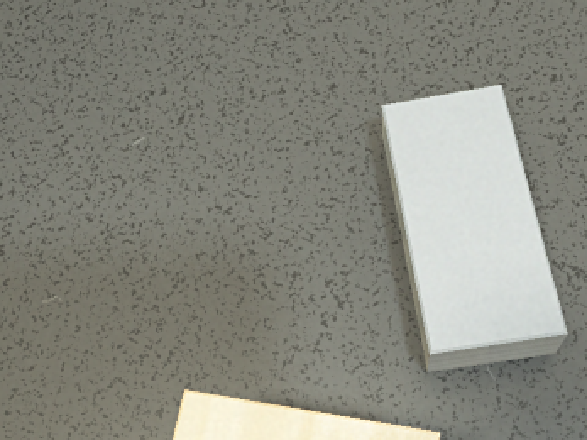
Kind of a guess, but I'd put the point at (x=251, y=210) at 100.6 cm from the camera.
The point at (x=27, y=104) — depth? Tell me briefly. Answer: The camera is 24.8 cm from the point at (x=27, y=104).
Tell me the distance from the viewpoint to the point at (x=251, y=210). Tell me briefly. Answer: It's roughly 22.4 cm from the lens.
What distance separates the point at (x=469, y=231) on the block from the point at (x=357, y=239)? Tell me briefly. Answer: Around 3.3 cm, point to point.
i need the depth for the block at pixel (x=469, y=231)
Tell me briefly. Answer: Depth: 19.5 cm.
